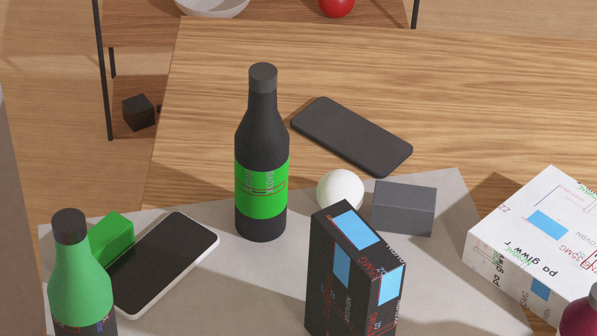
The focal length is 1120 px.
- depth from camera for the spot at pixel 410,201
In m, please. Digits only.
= 1.277
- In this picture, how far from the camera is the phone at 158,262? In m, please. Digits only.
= 1.248
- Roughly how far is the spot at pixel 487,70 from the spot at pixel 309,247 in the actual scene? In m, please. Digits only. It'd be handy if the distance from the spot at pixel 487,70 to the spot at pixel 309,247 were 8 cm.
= 0.524
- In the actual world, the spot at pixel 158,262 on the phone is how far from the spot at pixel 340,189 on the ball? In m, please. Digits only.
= 0.222
